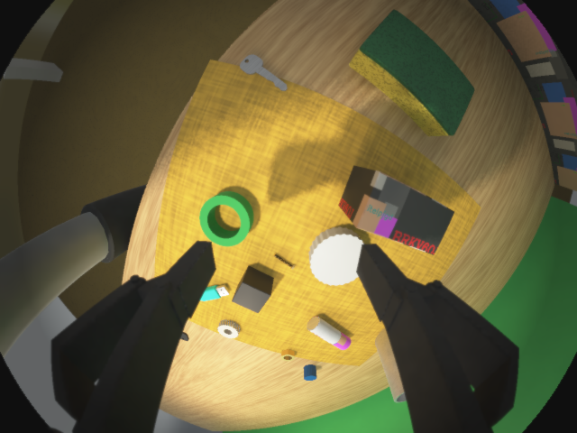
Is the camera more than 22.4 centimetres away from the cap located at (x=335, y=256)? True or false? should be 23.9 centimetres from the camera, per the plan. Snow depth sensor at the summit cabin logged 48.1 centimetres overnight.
false
